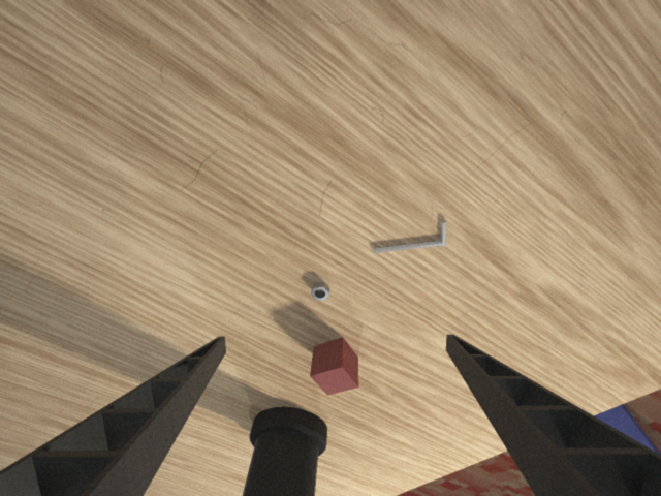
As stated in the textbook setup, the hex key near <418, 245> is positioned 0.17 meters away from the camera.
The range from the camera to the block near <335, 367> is 0.202 meters.
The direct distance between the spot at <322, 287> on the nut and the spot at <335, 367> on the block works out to 0.057 meters.
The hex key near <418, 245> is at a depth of 0.17 meters.
